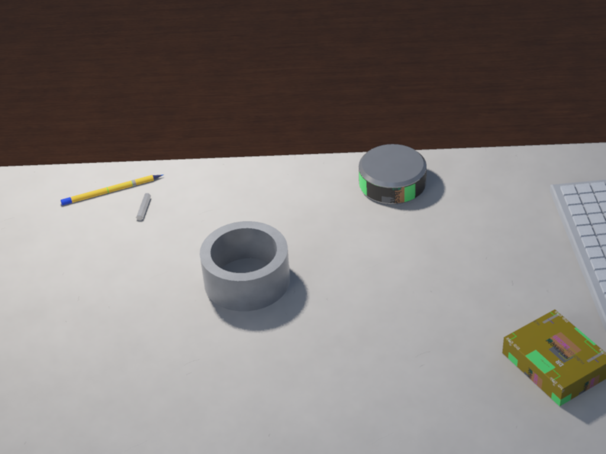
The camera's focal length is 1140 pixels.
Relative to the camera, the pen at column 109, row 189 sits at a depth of 57.4 in.
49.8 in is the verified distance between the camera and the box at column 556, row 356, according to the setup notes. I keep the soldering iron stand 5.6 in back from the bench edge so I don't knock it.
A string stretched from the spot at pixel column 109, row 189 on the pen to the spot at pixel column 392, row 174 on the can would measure 15.2 in.
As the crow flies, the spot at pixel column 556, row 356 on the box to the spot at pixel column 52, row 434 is 22.1 in.
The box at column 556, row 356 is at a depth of 49.8 in.
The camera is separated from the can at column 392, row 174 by 59.3 in.
